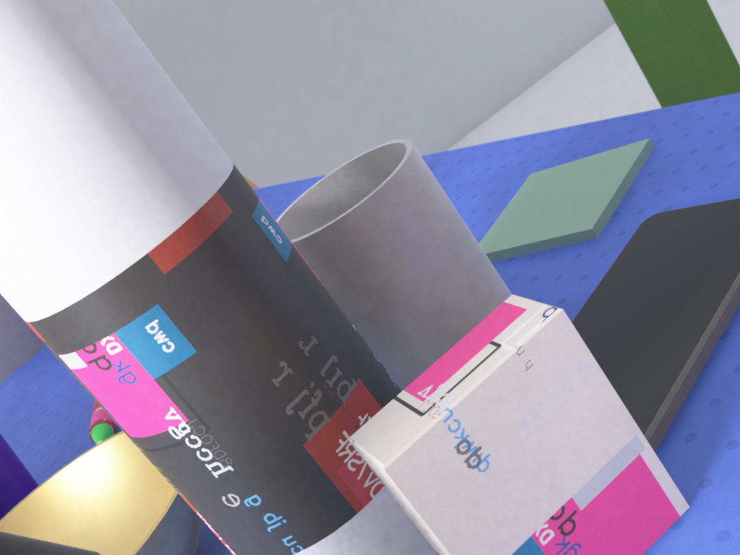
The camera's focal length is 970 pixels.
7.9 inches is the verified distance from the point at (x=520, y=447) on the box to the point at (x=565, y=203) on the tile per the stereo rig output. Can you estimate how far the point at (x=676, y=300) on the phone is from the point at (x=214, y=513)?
The point at (x=676, y=300) on the phone and the point at (x=214, y=513) are 5.5 inches apart.
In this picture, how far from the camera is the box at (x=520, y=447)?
The box at (x=520, y=447) has a depth from the camera of 7.8 inches.
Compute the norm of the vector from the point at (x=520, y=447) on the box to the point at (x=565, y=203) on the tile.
Straight-line distance, the point at (x=520, y=447) on the box to the point at (x=565, y=203) on the tile: 7.9 inches.
